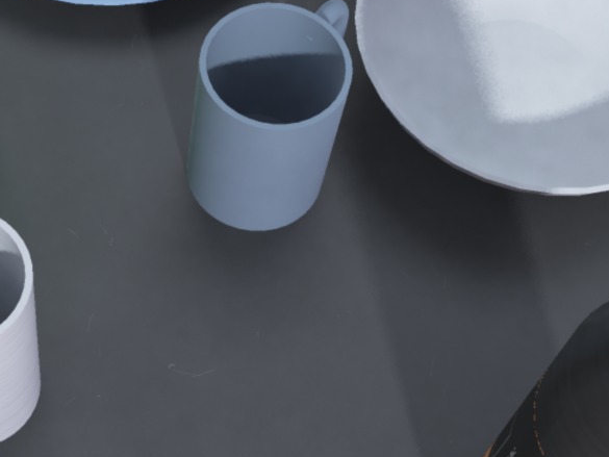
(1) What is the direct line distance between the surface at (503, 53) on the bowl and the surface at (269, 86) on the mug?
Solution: 140mm
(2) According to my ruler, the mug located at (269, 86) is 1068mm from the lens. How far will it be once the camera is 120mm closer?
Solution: 948mm
